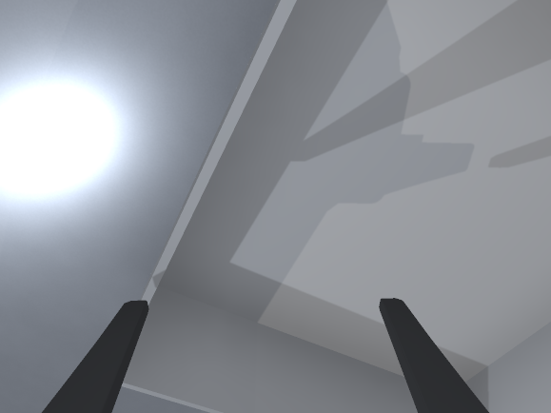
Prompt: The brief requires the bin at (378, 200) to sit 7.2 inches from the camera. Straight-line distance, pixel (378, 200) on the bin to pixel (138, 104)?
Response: ~4.3 inches

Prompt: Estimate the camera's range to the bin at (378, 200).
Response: ~6.4 inches

